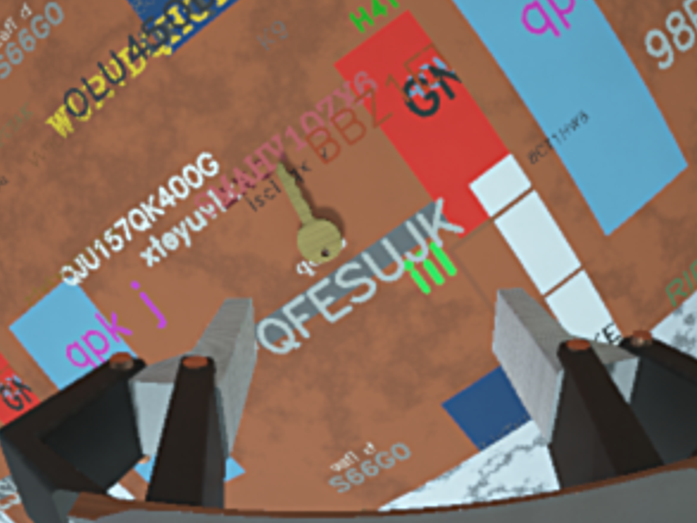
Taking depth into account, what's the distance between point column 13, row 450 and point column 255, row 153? Straight line: 7.4 inches.
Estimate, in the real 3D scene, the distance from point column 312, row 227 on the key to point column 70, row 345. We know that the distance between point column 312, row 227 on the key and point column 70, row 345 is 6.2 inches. 6.2 inches, as you mentioned.
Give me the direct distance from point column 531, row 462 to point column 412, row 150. I get 47.6 inches.
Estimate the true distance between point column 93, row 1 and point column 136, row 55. 1.5 inches
